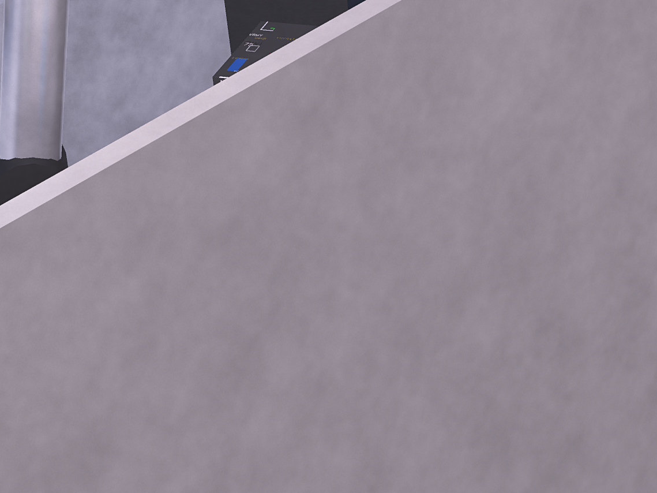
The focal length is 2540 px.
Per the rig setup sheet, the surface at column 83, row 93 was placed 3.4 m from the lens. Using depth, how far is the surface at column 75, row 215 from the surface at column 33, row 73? approx. 1.08 m
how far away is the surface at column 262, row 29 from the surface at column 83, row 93 approx. 0.34 m
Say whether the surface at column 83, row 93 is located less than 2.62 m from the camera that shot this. no
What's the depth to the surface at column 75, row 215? approx. 1.73 m
